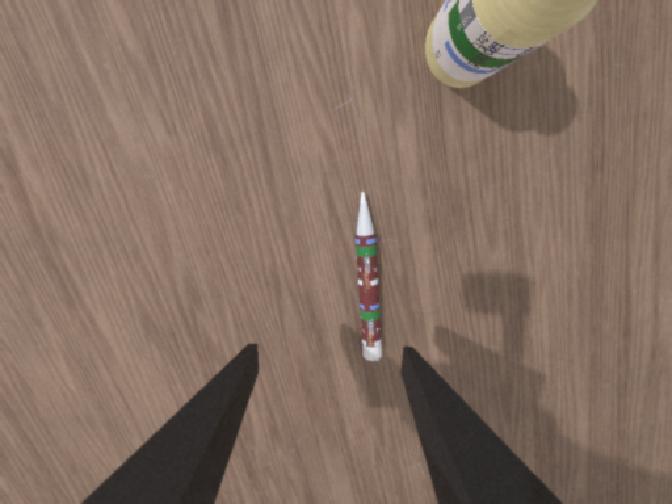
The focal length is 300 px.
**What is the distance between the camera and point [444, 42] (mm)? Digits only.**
164

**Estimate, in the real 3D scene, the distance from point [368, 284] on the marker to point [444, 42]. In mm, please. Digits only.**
154

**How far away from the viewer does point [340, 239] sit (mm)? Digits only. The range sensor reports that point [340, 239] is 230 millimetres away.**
230

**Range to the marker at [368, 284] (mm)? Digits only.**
223

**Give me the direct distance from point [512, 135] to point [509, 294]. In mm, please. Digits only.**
122

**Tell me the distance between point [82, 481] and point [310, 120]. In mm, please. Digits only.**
406

